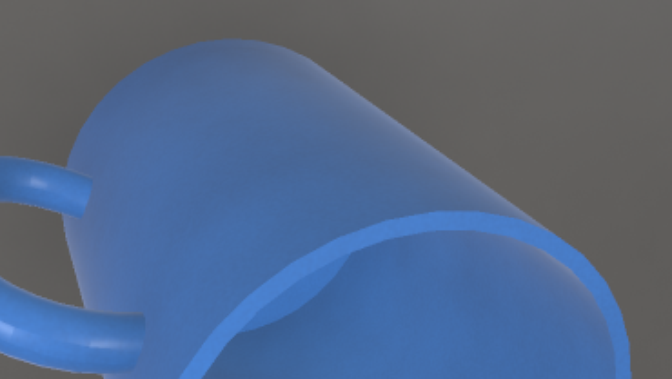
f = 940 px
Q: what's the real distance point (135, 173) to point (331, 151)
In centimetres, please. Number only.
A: 4.6
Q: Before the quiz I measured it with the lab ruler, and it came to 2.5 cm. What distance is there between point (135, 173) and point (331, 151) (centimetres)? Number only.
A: 2.5
